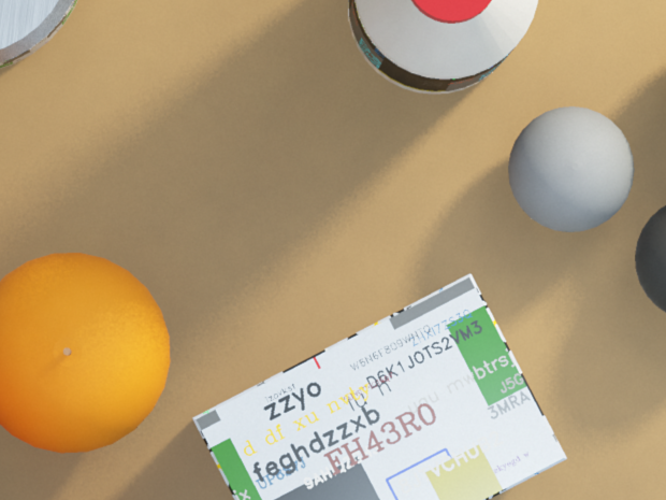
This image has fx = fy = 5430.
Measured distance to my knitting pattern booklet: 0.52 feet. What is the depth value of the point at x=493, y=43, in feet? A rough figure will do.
Approximately 6 feet.
